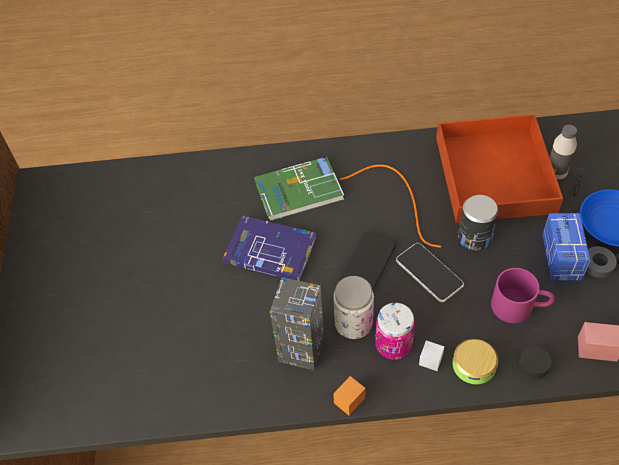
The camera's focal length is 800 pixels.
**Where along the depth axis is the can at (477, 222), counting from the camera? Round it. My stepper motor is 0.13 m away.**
It's 1.7 m away.

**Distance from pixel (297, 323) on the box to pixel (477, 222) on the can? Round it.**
The distance is about 0.5 m.

